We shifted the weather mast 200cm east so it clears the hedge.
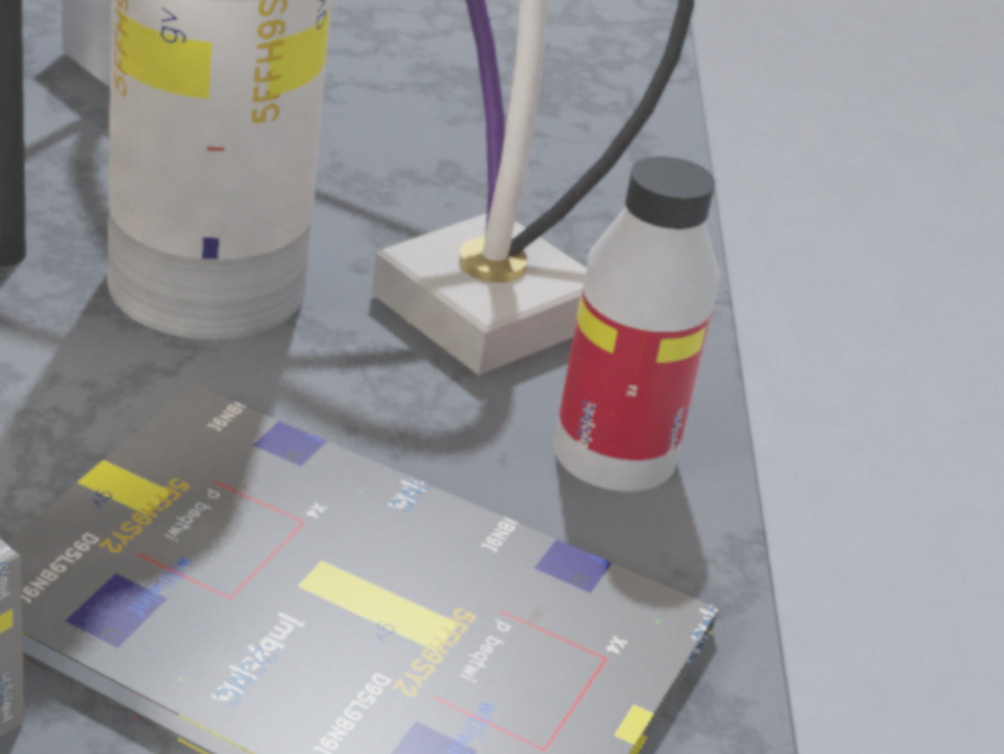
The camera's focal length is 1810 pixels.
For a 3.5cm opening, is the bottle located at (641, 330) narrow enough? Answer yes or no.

No

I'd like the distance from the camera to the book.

61cm

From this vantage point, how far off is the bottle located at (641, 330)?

65.8cm

